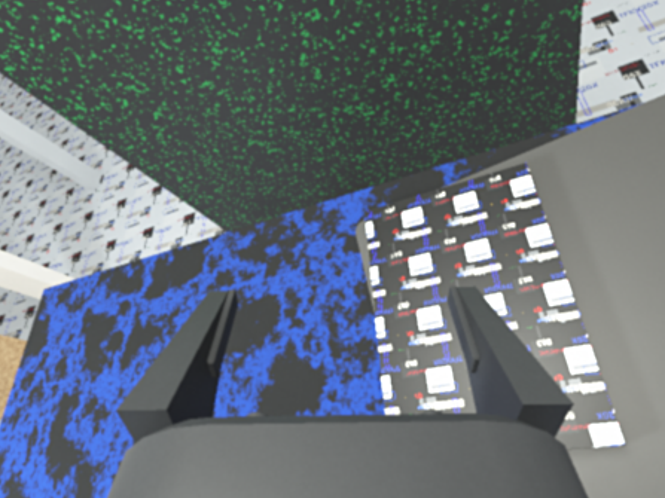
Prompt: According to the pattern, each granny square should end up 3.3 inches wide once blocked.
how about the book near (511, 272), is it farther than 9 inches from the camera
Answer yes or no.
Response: yes

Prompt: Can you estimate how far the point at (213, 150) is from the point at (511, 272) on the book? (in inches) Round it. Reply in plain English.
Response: They're about 29 inches apart.

